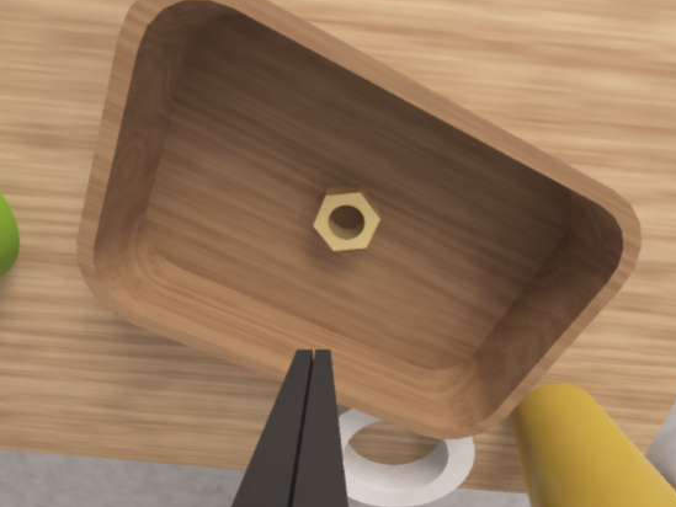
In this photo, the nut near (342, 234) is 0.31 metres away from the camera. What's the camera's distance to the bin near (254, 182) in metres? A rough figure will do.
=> Roughly 0.31 metres
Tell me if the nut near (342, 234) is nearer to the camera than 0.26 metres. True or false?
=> False
